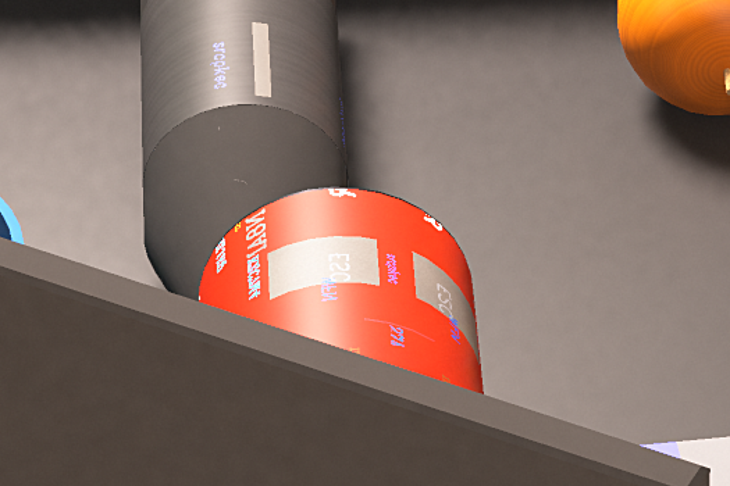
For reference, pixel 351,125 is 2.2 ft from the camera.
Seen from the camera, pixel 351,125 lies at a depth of 2.2 ft.
